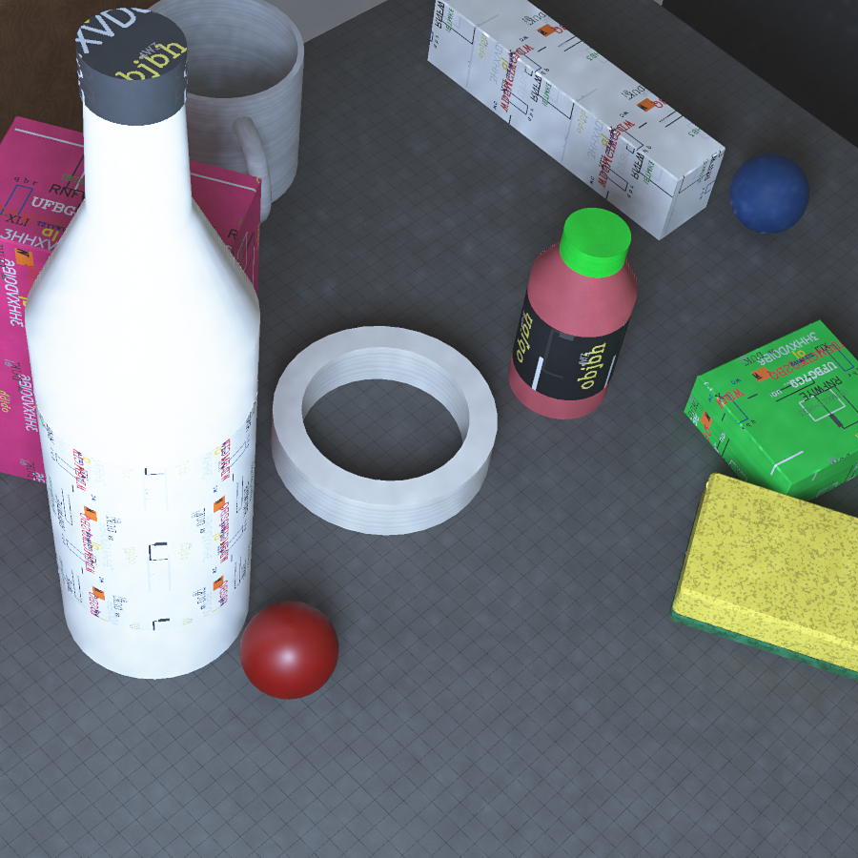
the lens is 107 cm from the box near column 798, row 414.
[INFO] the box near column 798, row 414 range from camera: 107 cm
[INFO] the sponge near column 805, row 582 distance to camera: 100 cm
